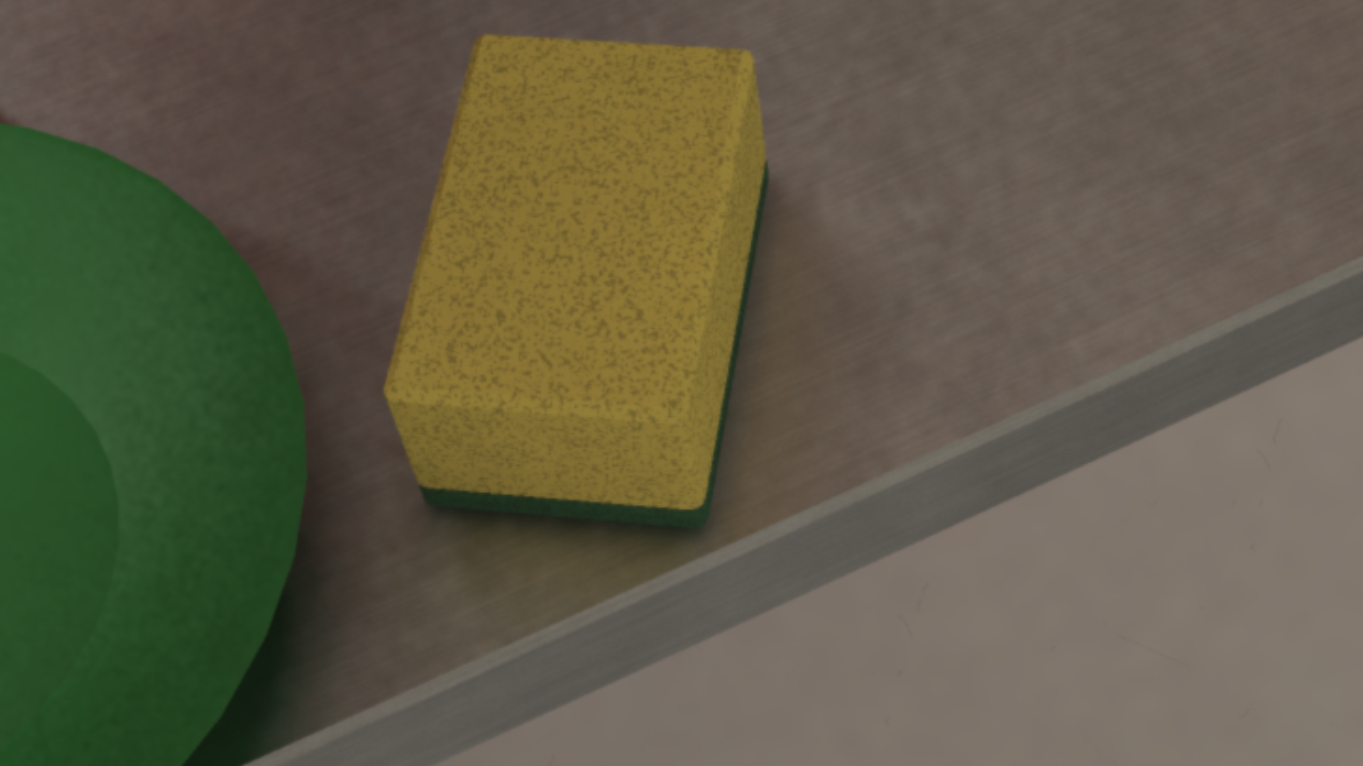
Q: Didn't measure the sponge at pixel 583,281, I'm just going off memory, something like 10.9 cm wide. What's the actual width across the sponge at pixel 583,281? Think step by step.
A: Depth: about 50.5 cm
Endpoints: (422, 248), (745, 305)
Apparent span = sqrt((745 - 422)^2 + (305 - 248)^2) = 328 px
Focal length: about 2640 px
Physical span = depth * apparent span / focal length = 50.5 * 328 / 2640 = 6.3 cm
